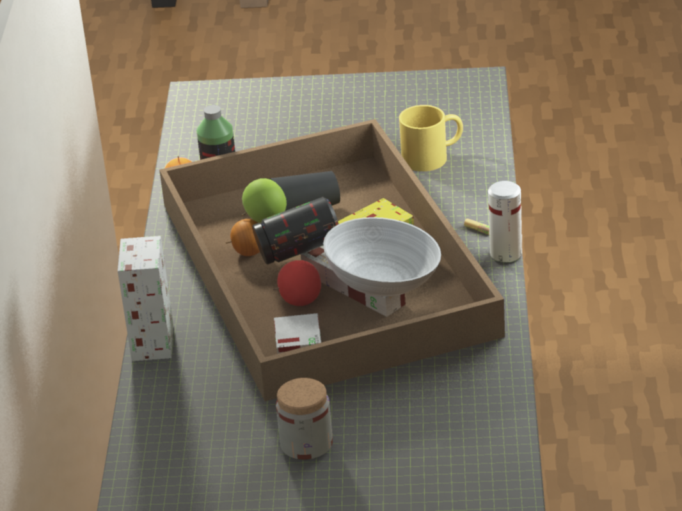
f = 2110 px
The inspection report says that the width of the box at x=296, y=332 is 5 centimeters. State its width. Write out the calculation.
Real size: about 5.0 cm, as given
No estimate is needed, so the answer is 5.0 cm.
